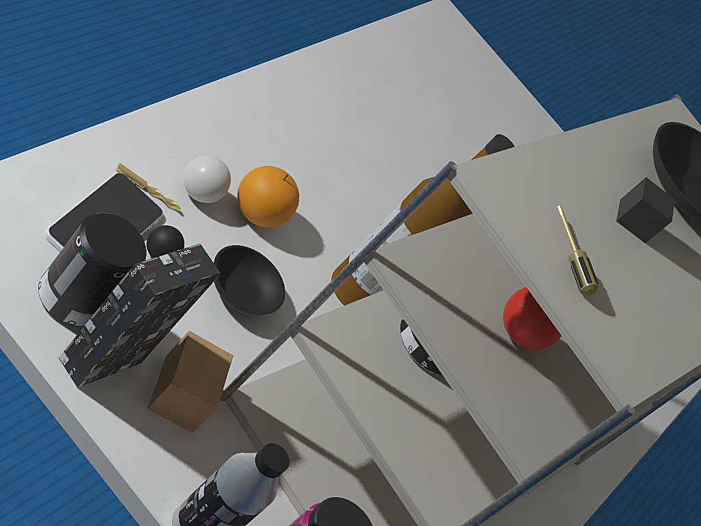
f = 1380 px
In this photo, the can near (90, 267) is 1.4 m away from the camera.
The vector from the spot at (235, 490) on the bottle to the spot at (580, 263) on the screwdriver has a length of 0.39 m.
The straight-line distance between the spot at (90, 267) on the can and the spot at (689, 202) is 0.61 m.
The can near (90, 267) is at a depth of 1.4 m.
